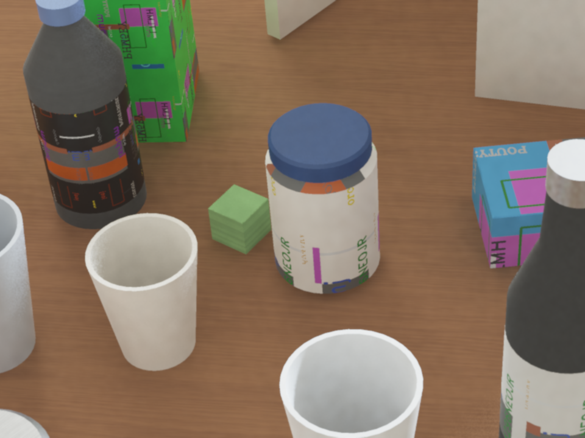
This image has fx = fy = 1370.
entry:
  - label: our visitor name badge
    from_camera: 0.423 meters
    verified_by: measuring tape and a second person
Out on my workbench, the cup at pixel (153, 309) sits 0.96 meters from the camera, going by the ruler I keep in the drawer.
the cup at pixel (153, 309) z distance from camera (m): 0.96
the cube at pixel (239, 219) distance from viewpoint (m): 1.081
